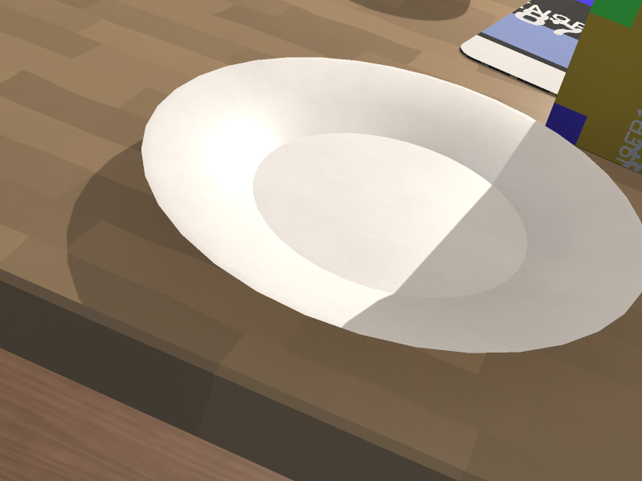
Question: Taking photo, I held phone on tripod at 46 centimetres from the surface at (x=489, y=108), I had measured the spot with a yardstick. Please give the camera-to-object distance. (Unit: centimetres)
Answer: 46 centimetres.

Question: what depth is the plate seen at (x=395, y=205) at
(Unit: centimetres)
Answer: 39.6 centimetres.

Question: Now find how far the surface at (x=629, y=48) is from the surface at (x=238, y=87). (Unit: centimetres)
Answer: 19.4 centimetres.

